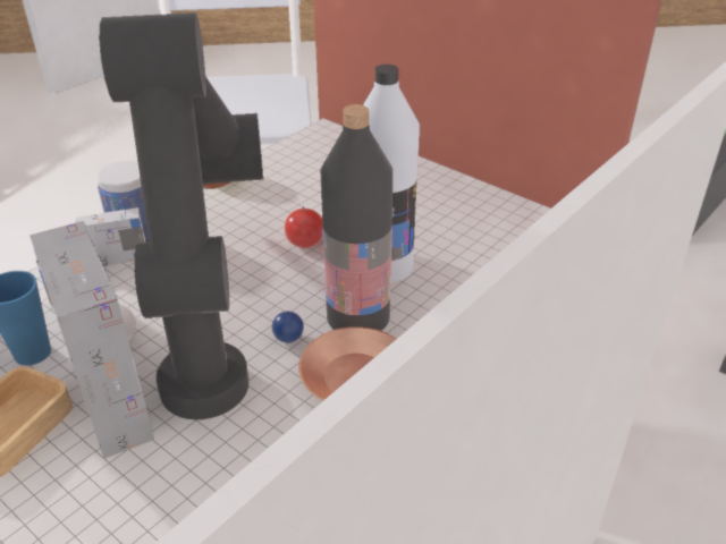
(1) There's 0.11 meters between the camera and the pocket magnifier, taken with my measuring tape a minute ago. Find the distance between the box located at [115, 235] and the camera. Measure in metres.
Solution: 1.128
